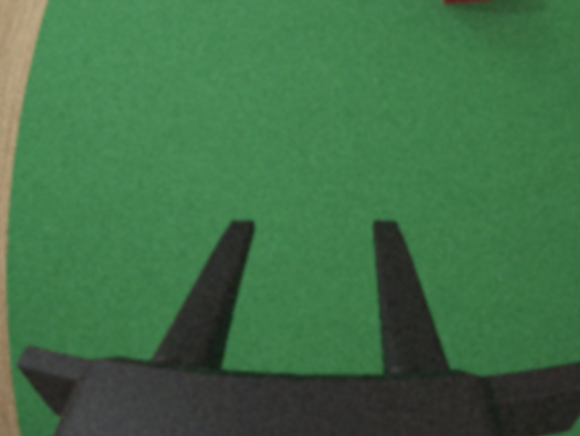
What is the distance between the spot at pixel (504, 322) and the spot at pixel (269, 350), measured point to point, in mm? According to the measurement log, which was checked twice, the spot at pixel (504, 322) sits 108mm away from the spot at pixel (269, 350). 108mm
